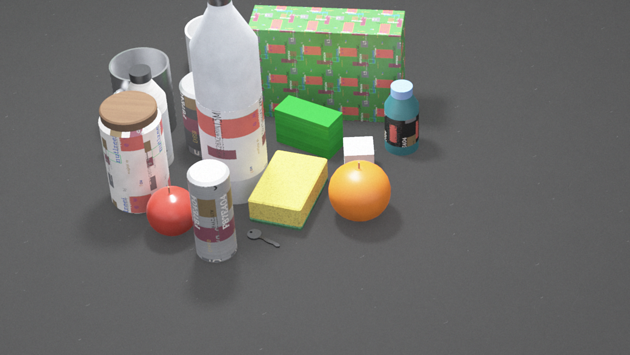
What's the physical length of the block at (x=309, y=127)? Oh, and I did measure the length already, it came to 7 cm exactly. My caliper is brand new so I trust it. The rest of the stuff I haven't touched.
7 cm
